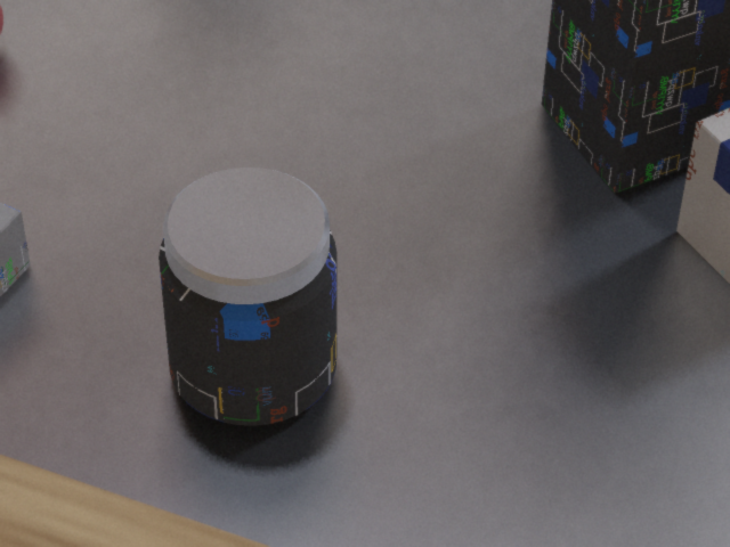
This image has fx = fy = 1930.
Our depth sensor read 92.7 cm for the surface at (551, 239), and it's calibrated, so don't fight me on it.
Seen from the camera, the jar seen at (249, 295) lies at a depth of 78.3 cm.
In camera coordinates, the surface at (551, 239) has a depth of 92.7 cm.
